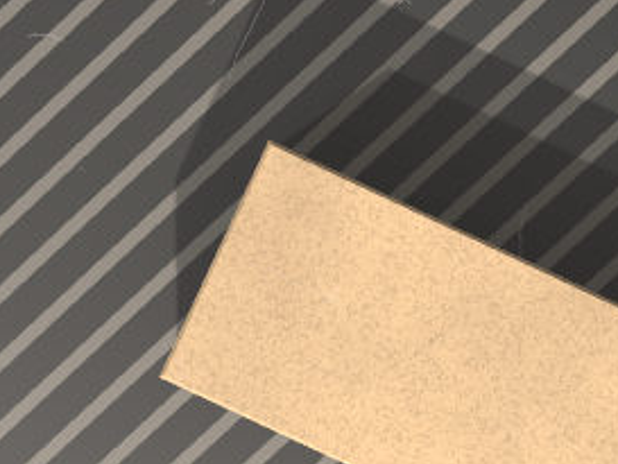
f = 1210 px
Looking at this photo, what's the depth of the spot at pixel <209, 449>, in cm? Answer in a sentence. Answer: Its depth is about 27.6 centimetres.
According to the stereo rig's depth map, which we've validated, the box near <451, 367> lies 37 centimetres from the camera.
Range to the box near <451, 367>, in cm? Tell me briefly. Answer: Using the given value, 37 centimetres.
